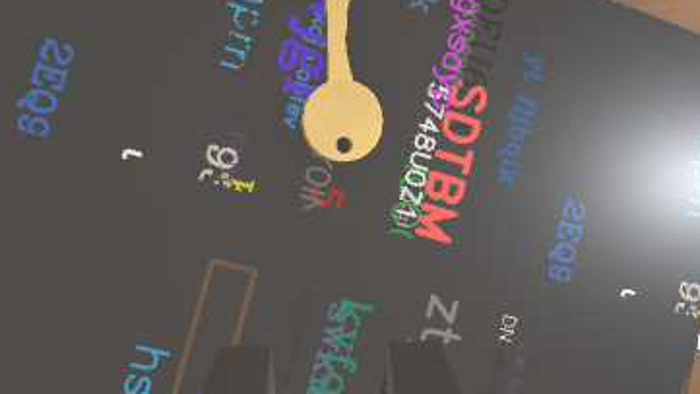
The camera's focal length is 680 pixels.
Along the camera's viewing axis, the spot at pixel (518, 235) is 17.4 cm out.
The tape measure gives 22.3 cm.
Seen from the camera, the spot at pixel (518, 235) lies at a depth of 22.3 cm.
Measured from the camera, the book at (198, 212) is 19.5 cm away.
